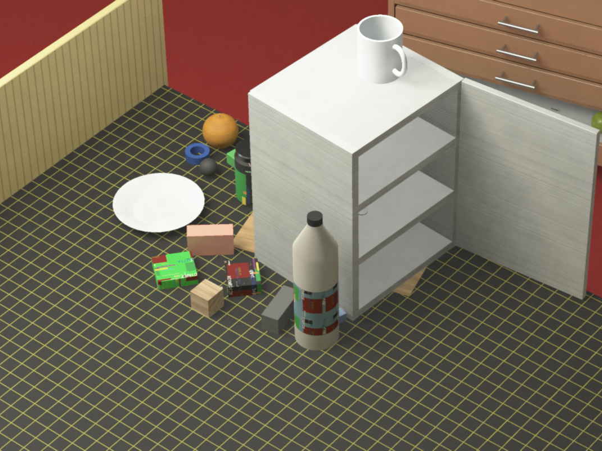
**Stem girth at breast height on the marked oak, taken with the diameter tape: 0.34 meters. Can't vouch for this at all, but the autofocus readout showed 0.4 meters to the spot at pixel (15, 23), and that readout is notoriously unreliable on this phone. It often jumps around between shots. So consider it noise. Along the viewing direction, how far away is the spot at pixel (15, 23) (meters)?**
I'd estimate 6.41 meters.

